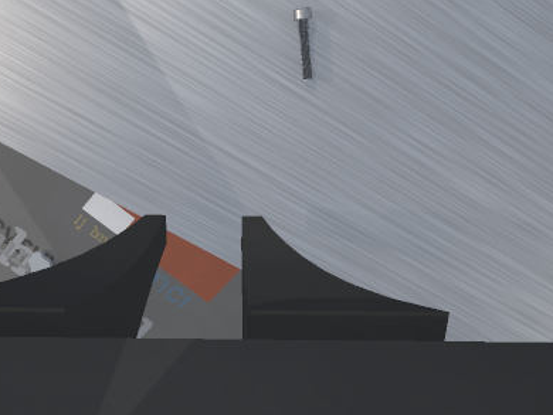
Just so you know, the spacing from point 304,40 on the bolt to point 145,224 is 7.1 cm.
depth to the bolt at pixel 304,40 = 11.1 cm
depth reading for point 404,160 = 13.3 cm
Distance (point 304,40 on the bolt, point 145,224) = 7.1 cm
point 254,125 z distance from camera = 12.4 cm
